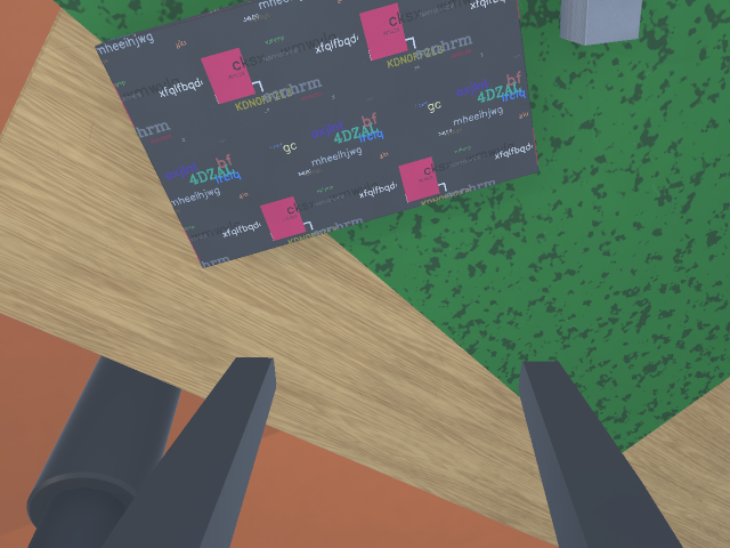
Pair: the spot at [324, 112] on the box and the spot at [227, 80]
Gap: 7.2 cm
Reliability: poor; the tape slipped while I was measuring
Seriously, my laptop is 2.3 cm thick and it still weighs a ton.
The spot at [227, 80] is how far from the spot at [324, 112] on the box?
5.5 cm

